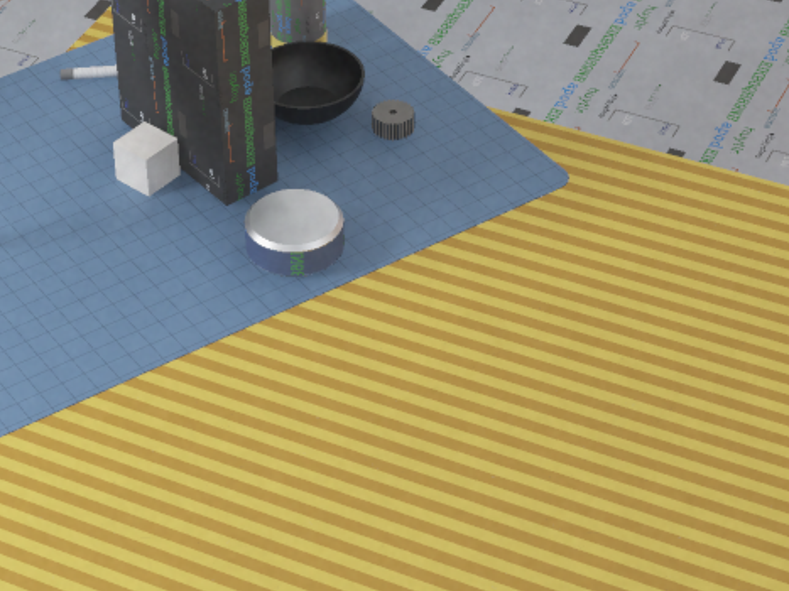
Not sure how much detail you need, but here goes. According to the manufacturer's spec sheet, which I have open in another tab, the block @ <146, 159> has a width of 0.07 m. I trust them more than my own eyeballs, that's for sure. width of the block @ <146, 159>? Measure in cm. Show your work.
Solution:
True size ≈ 7.0 cm (your figure)
Answer: 7.0 cm
